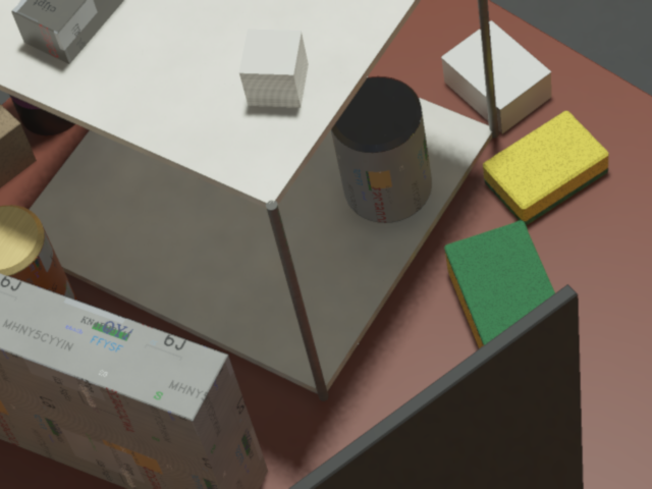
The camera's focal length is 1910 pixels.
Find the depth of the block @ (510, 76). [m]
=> approximately 1.61 m
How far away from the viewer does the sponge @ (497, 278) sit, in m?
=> approximately 1.504 m
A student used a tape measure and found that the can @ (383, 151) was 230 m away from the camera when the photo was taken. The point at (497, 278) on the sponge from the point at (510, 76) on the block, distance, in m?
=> approximately 0.199 m
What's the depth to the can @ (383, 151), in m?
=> 230 m can't be right. It looks like about 1.489 m.
